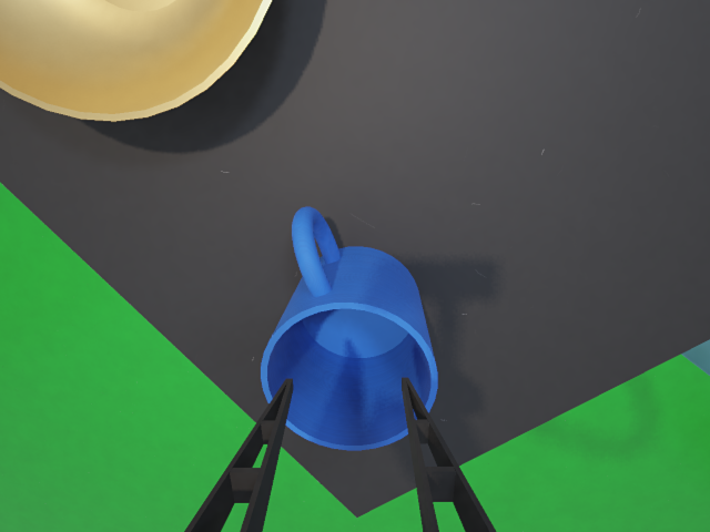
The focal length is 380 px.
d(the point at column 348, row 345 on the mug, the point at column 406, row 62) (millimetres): 173
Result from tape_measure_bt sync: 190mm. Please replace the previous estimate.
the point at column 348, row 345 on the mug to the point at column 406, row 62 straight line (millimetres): 190
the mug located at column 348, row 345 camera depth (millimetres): 280
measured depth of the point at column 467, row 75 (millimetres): 218
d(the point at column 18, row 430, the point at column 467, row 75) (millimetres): 2041
